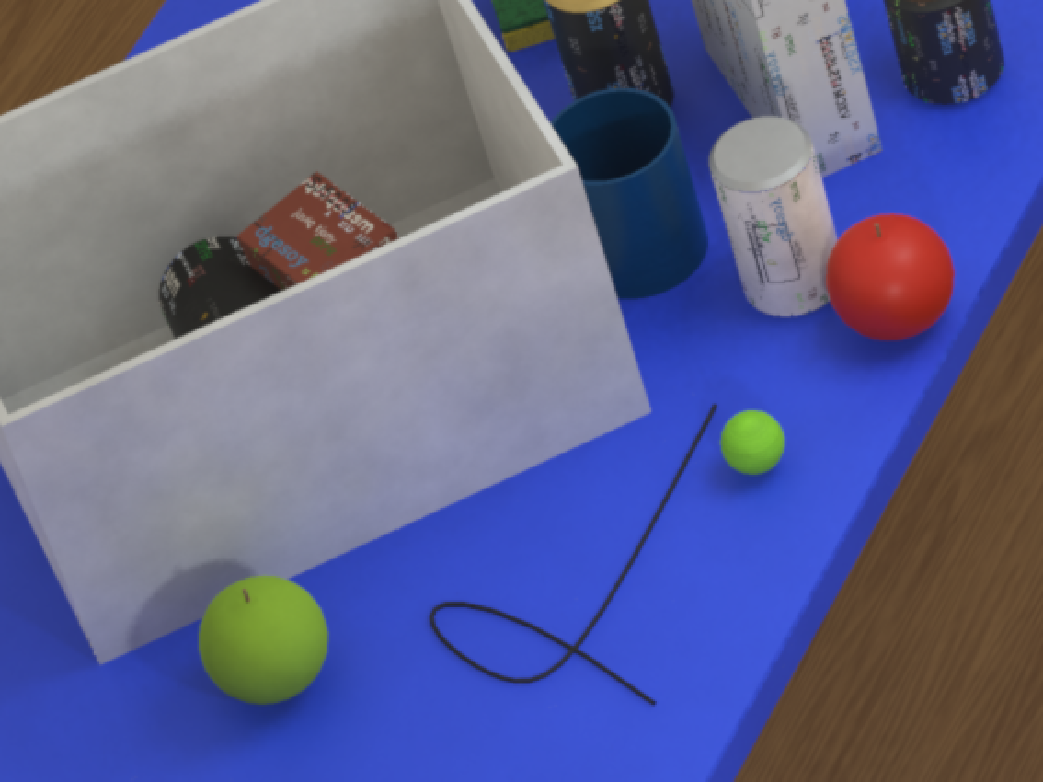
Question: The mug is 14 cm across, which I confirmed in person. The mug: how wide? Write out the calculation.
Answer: Physical size = 14.0 cm, as given
Answer: 14.0 cm
